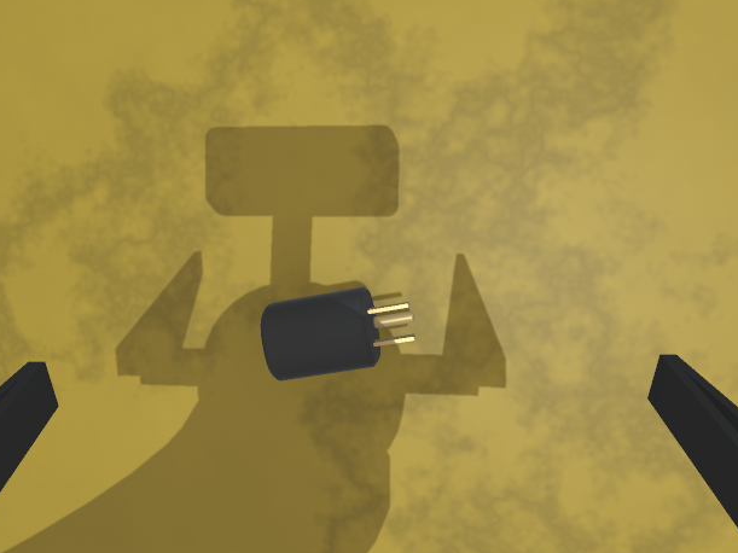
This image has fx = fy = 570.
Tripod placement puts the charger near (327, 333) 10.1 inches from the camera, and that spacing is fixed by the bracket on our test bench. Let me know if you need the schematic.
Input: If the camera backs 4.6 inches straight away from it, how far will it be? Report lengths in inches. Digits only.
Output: 14.7
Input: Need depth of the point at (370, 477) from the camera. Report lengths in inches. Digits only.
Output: 11.9
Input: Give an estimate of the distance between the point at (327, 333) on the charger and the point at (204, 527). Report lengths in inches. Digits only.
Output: 5.8
